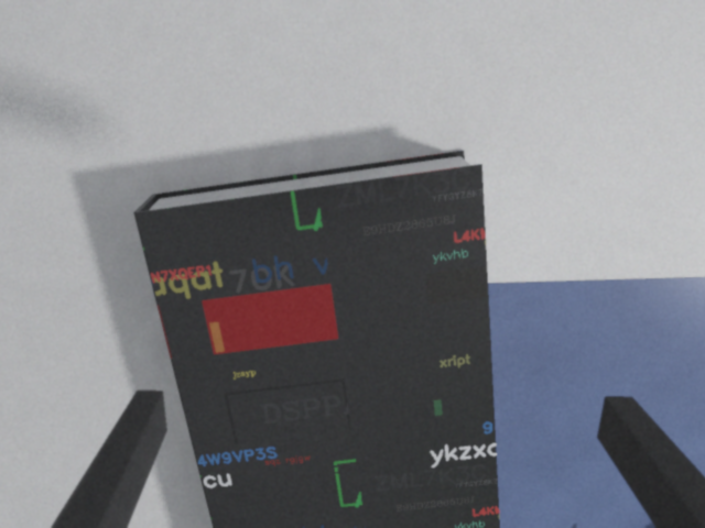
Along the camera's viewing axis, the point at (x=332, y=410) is 23.3cm out.
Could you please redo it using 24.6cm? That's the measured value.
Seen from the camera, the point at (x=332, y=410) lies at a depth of 24.6cm.
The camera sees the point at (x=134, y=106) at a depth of 22.9cm.
